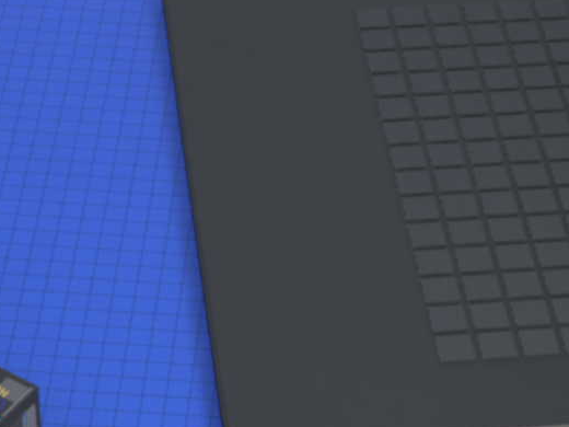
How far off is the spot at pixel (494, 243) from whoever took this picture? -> Around 1.111 m.
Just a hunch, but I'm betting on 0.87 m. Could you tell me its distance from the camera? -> Around 1.111 m.
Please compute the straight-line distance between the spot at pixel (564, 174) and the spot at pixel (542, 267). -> Around 0.068 m.
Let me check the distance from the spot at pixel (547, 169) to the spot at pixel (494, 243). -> Around 0.062 m.
